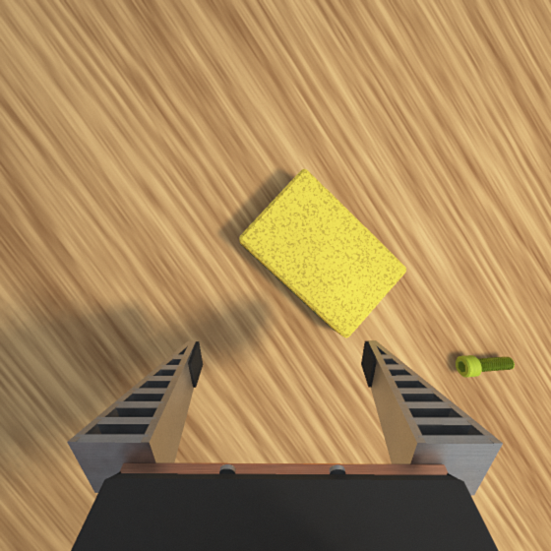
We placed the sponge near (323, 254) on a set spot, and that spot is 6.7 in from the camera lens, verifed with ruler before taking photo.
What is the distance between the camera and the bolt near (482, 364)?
7.7 in
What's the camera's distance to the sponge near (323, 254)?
6.7 in
